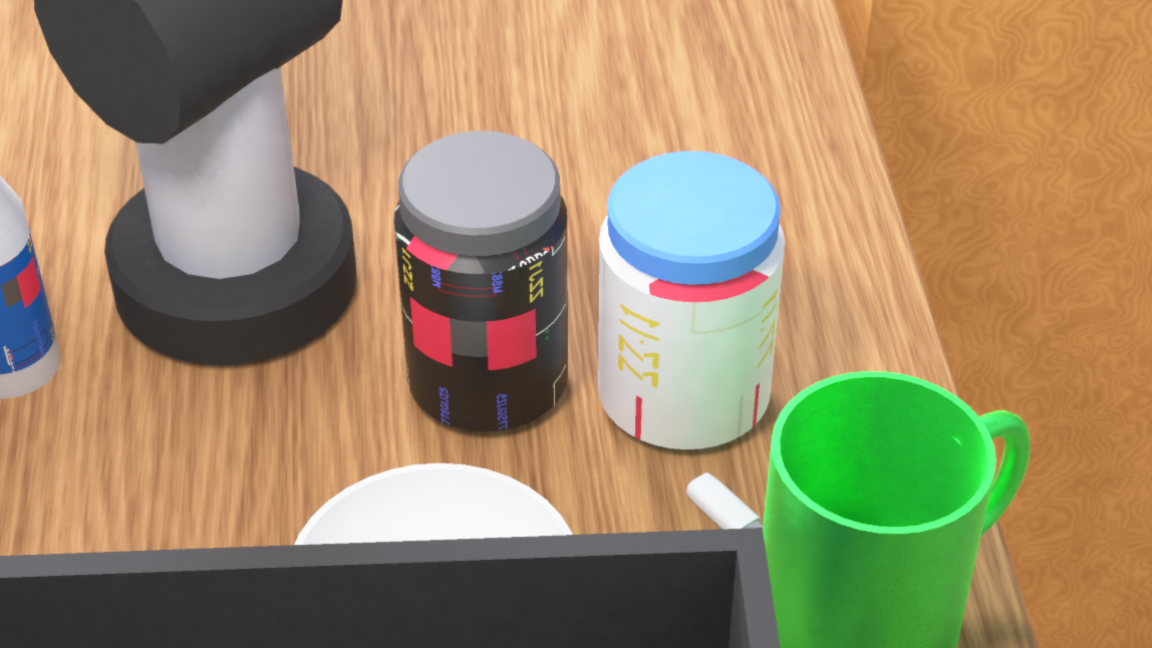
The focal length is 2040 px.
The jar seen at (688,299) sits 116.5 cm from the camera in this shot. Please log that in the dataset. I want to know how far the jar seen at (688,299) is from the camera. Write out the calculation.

Depth: about 116.5 cm (your figure)
So the depth is 116.5 cm.
